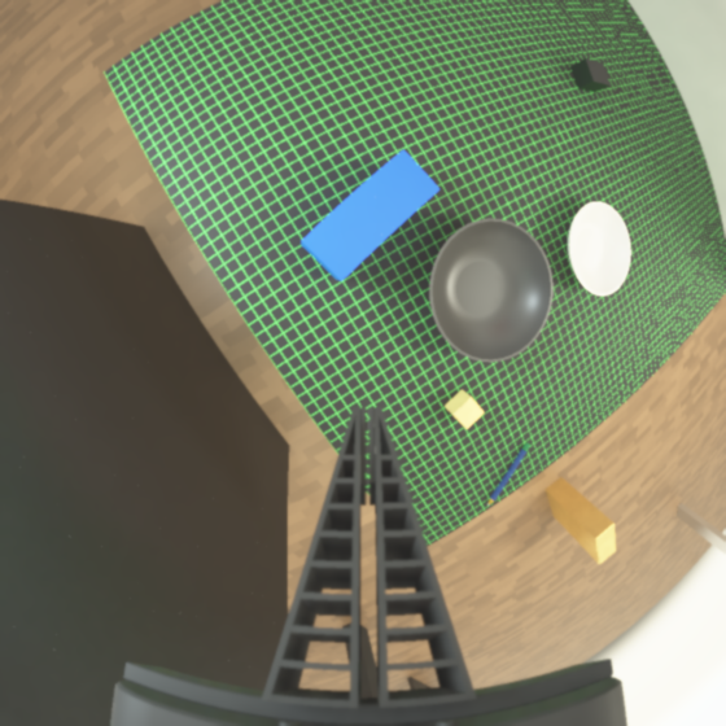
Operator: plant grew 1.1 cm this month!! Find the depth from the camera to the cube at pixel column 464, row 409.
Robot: roughly 41.7 cm
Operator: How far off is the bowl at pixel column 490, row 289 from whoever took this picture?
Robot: roughly 41.1 cm
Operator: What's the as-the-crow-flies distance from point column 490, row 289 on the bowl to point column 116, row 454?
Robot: roughly 52.7 cm
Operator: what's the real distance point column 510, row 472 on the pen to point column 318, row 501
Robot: roughly 89.4 cm
